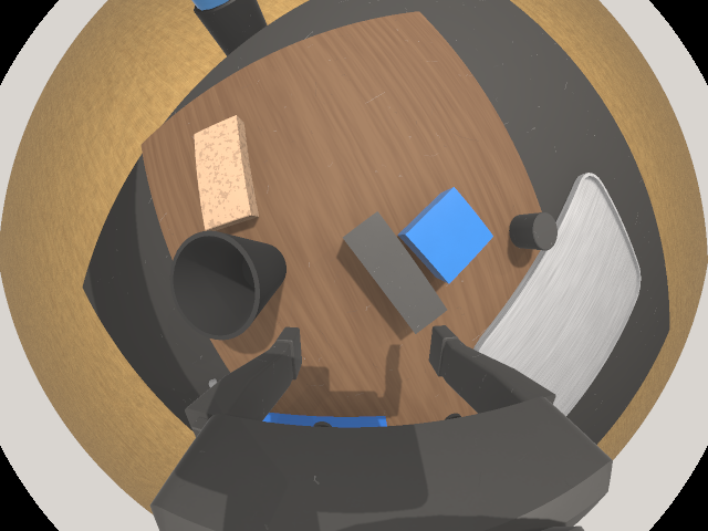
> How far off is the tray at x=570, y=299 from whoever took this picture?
22.4 centimeters.
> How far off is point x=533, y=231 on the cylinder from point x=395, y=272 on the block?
13.3 centimeters.
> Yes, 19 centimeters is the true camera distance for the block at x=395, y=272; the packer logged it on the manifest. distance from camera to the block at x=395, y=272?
19 centimeters.
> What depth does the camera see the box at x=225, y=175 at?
19.4 centimeters.
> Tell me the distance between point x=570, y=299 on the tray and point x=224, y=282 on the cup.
38.7 centimeters.
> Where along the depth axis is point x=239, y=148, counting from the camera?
19.1 centimeters.
